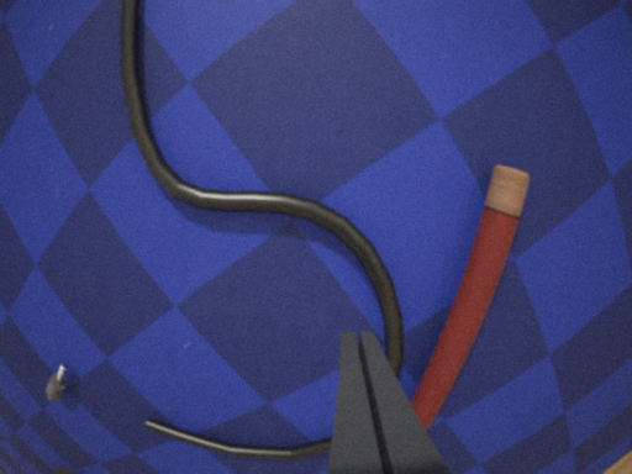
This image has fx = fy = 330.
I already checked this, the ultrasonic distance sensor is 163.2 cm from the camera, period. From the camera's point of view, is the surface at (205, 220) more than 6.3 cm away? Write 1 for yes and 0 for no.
1

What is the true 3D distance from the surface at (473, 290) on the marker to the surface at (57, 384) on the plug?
~19.2 cm

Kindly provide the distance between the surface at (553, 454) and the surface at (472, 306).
~15.1 cm

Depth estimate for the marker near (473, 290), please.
~8.9 cm

